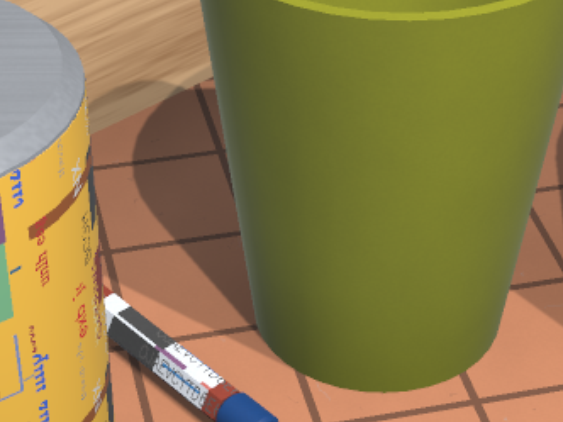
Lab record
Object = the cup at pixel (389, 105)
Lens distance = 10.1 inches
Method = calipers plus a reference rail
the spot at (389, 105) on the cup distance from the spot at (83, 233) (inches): 2
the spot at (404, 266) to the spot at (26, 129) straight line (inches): 3.1
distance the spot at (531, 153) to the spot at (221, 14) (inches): 2.2
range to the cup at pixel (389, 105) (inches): 10.1
